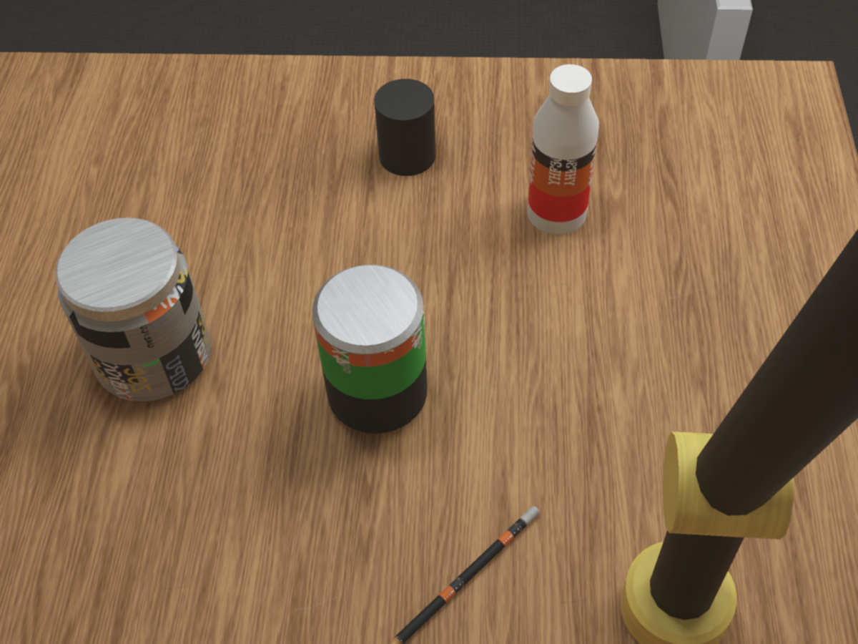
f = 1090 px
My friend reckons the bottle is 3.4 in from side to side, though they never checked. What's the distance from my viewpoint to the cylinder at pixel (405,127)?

35.1 in.

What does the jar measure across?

3.4 in.

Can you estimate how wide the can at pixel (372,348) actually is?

2.8 in.

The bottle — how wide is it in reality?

1.9 in.

